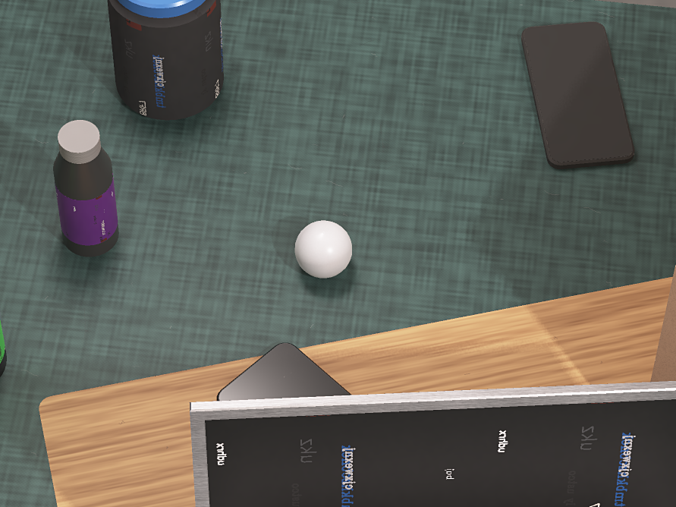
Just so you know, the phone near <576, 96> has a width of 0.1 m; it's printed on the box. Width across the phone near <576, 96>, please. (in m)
0.1

